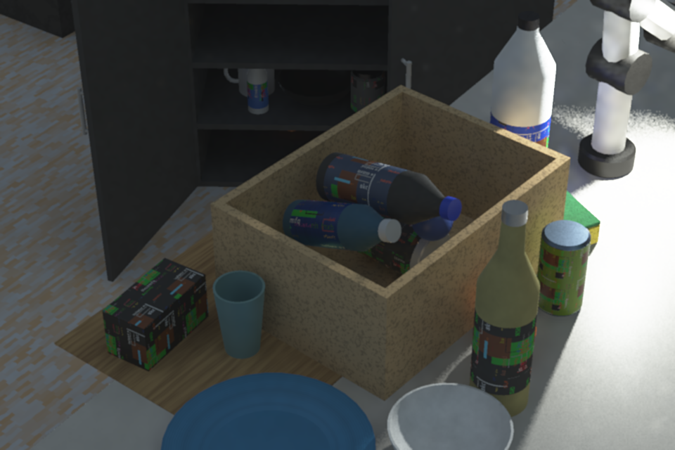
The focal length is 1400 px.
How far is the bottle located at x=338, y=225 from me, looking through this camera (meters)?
1.84 meters
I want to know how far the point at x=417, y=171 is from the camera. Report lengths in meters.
2.13 meters
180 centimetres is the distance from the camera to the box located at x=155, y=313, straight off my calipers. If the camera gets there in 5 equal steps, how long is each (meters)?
0.36 meters
